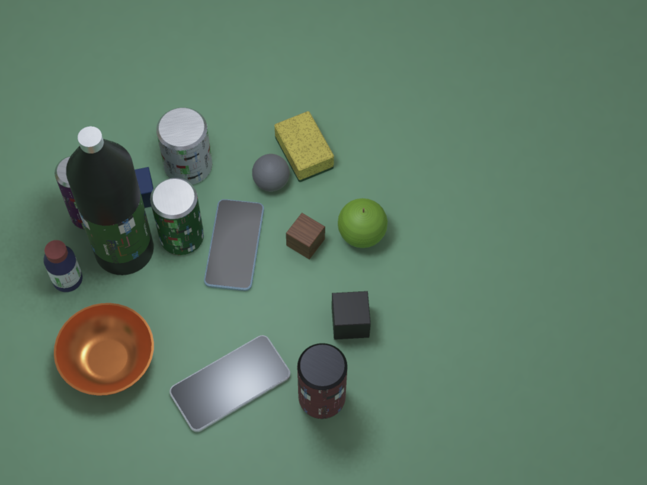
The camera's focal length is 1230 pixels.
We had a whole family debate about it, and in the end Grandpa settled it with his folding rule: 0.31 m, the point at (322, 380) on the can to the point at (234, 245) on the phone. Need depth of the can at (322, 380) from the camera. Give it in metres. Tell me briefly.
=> The camera is 1.62 m from the can at (322, 380).
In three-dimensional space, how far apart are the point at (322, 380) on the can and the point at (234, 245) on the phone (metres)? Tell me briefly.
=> 0.31 m
